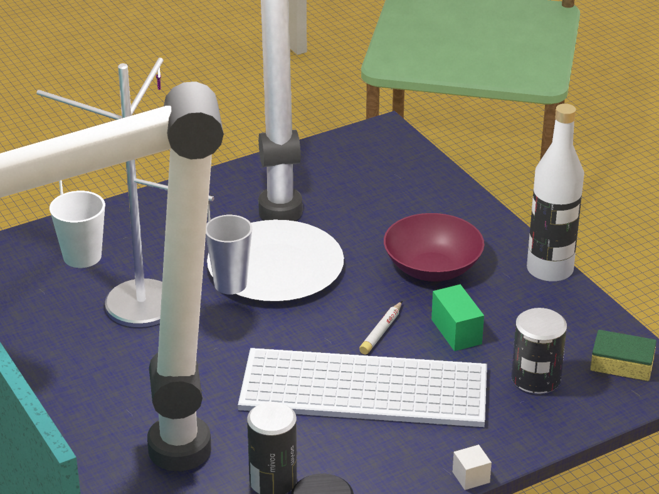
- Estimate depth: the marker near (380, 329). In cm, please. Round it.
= 259
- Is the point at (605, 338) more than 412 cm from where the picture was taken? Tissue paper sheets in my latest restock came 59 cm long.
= Nope
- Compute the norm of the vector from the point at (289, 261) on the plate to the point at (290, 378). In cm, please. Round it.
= 31
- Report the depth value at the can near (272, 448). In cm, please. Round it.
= 226
